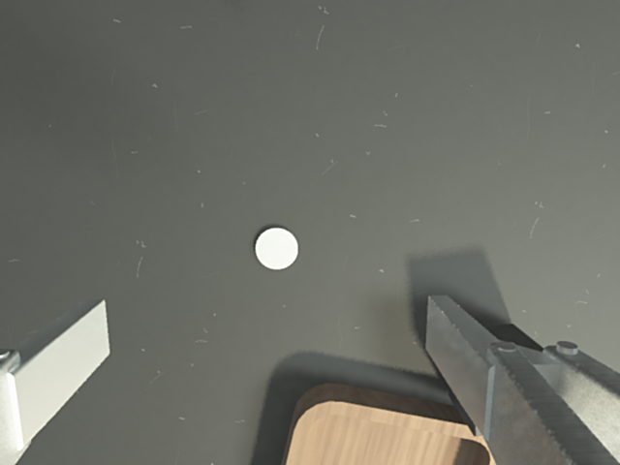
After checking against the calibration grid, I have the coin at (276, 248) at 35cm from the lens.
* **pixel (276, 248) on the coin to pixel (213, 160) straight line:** 8.2cm.
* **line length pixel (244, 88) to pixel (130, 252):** 15.3cm.
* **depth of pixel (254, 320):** 36.3cm.
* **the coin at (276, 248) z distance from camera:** 35cm.
